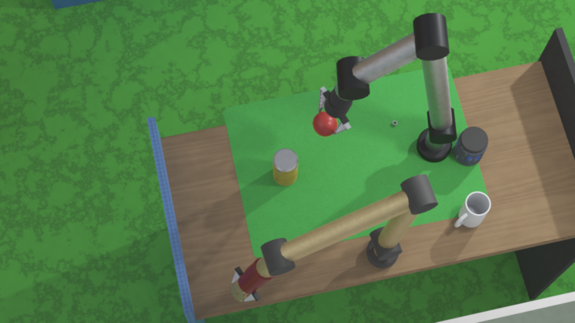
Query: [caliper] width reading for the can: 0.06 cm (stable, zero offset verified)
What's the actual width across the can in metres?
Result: It looks closer to 0.06 m, so I'd double-check that 0.06 cm.
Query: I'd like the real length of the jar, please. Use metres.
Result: close to 0.12 m
